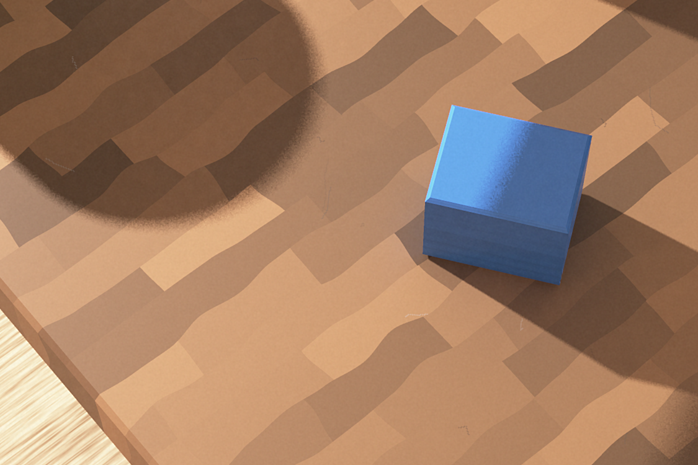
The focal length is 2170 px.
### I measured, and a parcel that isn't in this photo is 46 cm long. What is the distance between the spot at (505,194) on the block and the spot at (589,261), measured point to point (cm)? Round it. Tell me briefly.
Just about 5 cm.

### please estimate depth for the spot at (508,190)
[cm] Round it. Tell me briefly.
Maybe 64 cm.

